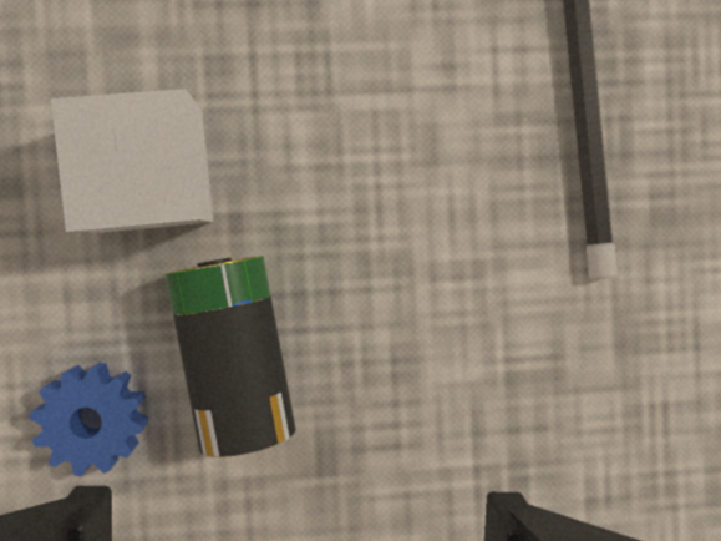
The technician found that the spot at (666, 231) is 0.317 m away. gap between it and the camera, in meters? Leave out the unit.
0.317
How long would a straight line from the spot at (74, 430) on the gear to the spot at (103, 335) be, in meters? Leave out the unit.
0.039
